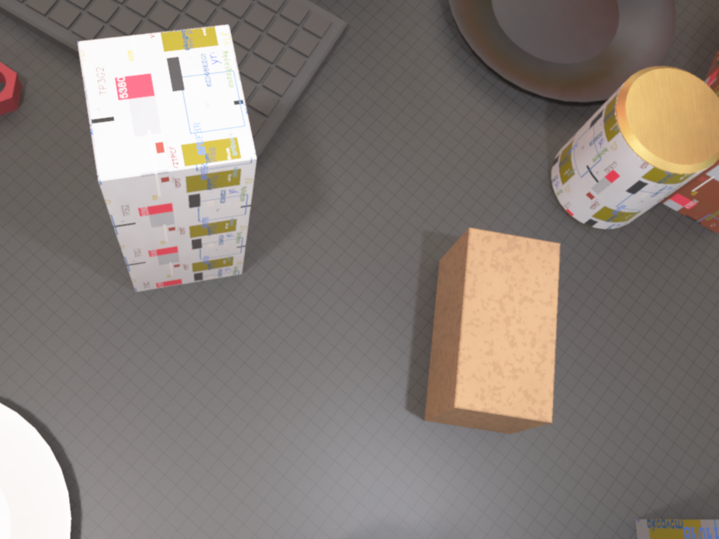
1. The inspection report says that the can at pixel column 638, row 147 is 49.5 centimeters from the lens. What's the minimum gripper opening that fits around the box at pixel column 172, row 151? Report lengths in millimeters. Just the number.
70
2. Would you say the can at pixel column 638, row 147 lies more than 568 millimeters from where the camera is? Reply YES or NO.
NO.
